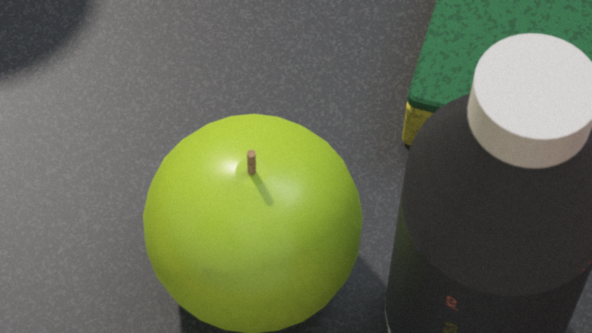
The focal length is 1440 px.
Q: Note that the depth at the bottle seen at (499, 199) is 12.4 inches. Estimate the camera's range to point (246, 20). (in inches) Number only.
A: 18.4
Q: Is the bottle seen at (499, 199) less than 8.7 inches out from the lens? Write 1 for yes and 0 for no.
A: 0
